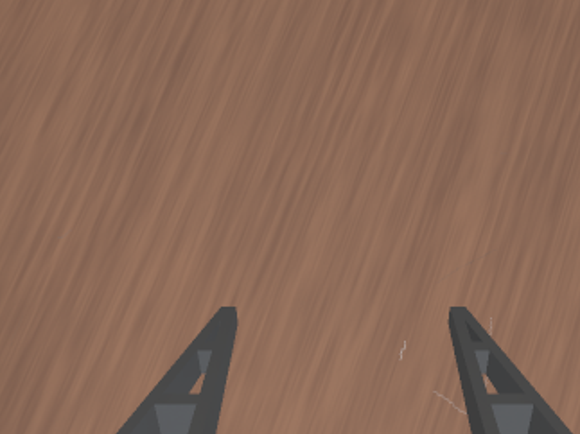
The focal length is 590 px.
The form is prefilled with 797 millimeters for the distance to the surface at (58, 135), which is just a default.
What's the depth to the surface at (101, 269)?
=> Around 227 millimeters
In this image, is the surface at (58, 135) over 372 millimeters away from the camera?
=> No
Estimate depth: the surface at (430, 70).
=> Around 233 millimeters
